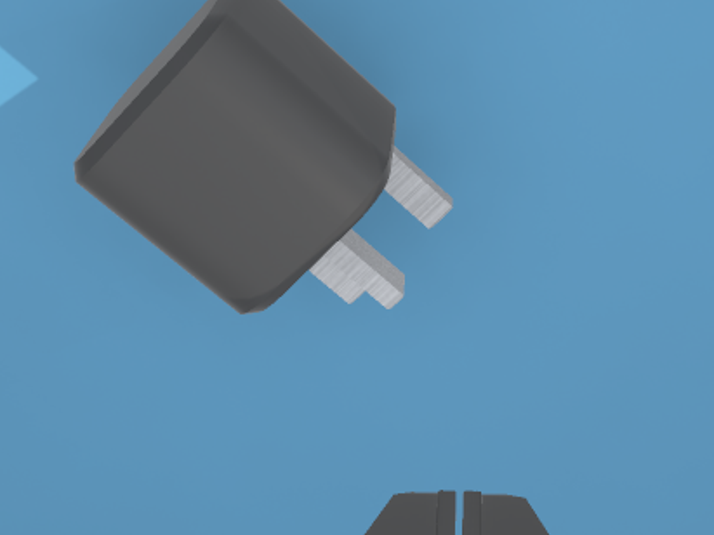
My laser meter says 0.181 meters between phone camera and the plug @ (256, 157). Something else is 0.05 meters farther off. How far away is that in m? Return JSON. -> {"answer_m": 0.231}
